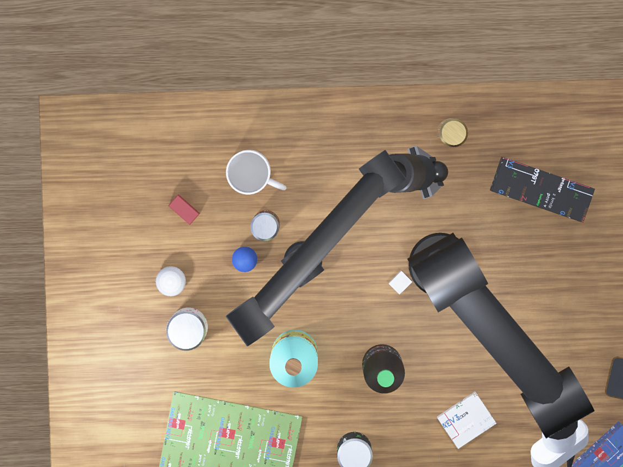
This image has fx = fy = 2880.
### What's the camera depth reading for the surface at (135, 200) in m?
5.48 m

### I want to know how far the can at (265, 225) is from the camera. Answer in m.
5.34 m

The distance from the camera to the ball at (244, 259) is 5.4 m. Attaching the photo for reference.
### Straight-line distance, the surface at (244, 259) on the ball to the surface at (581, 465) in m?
0.74 m

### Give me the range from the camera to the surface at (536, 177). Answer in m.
5.37 m

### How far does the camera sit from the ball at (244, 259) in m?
5.4 m

